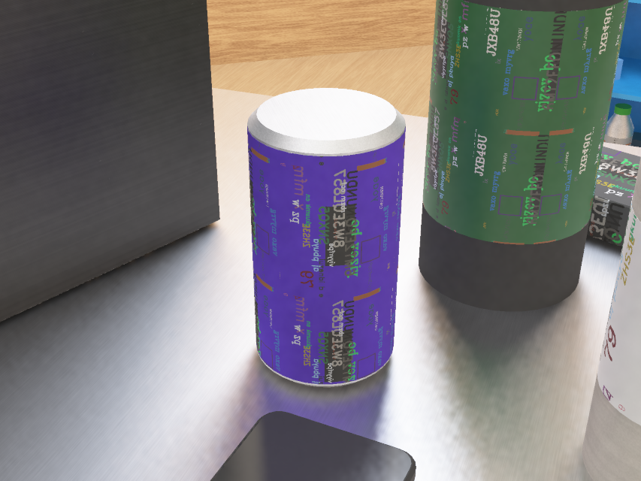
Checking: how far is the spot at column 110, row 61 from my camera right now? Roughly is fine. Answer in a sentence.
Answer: The spot at column 110, row 61 is at a depth of 44 cm.
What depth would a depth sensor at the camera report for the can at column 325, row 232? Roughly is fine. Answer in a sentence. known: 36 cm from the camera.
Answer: The z-distance from the camera to the can at column 325, row 232 is 36 cm.
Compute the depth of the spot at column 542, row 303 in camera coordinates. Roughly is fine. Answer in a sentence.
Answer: In camera coordinates, the spot at column 542, row 303 has a depth of 46 cm.
